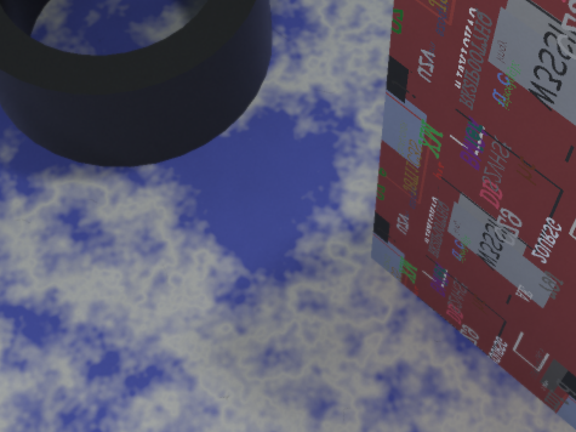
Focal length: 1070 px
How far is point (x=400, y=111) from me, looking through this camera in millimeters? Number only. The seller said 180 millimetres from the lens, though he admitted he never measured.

268

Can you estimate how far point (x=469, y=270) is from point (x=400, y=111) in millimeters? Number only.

62

